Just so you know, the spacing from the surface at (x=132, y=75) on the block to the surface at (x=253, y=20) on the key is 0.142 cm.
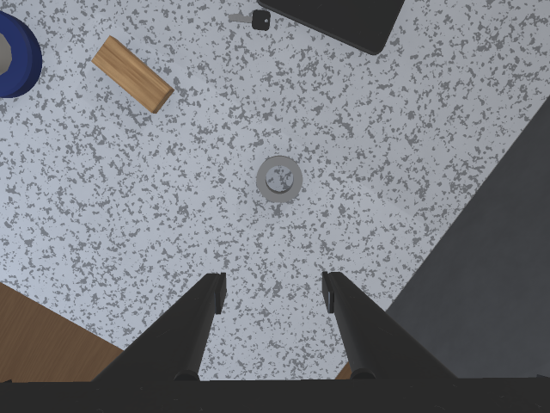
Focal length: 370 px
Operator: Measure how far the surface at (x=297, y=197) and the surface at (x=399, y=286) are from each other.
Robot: 0.169m
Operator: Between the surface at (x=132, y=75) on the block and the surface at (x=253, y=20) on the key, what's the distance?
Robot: 0.142 cm can't be right. It looks like about 0.142m.
